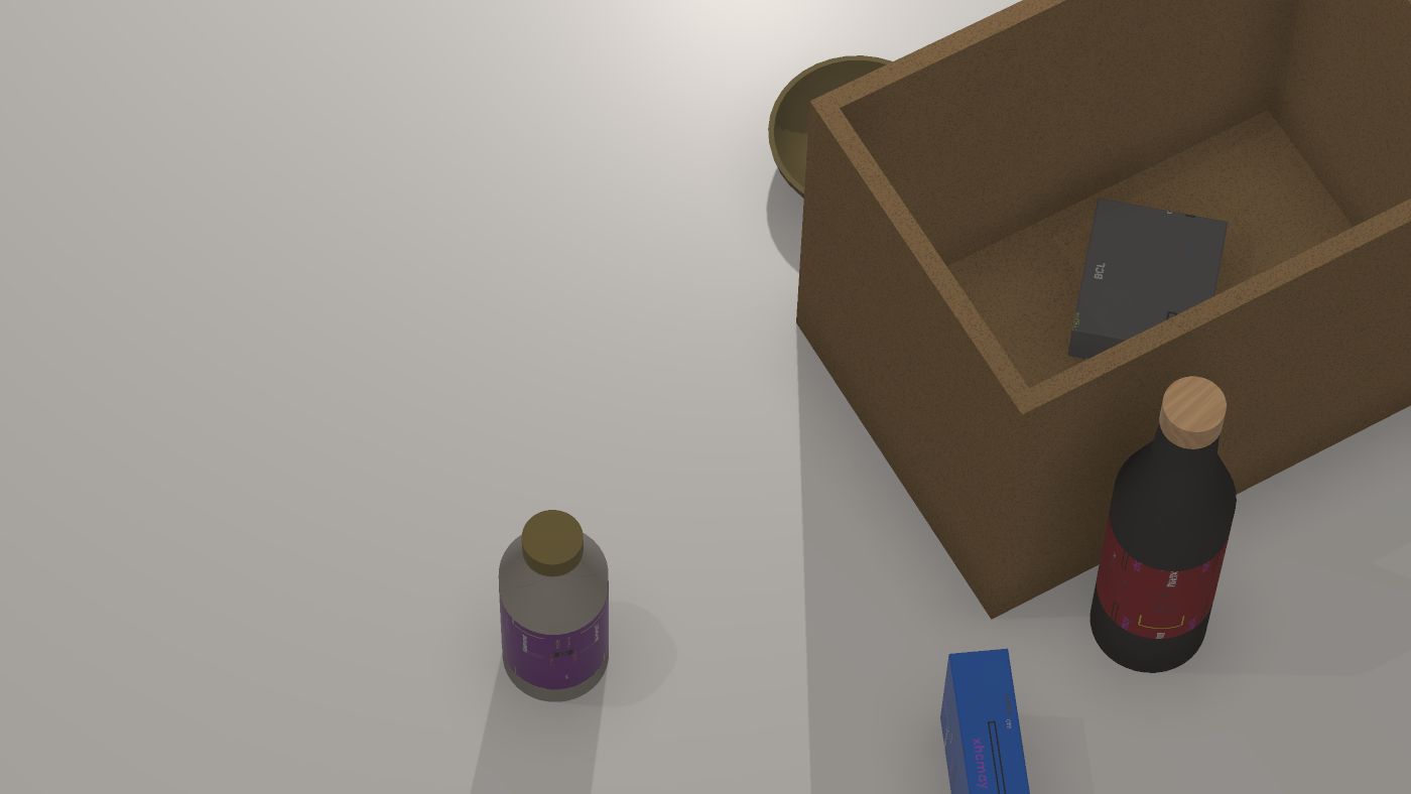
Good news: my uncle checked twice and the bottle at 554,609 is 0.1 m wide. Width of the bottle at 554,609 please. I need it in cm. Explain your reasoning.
Physical size = 10.0 cm (as stated)
Answer: 10.0 cm
